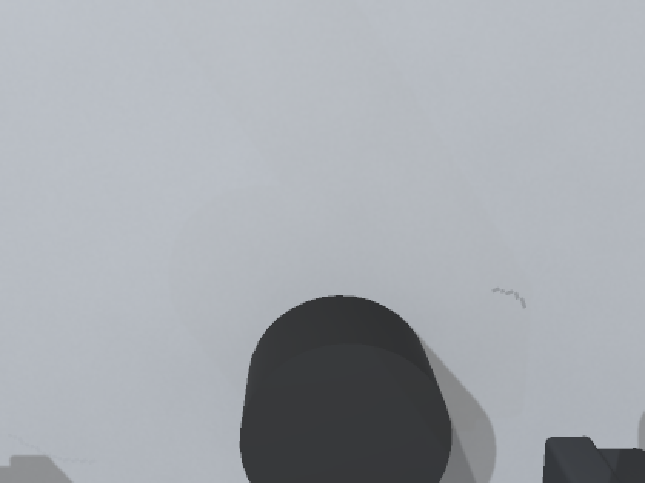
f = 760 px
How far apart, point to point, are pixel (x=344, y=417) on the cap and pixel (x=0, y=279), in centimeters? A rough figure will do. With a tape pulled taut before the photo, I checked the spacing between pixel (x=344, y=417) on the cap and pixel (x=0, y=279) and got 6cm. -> Straight line: 6cm.
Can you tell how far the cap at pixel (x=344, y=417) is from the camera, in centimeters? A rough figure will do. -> That's 11cm.
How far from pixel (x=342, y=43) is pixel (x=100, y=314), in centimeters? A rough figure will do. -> It comes to 6cm.
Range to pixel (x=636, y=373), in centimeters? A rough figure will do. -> 13cm from the camera.
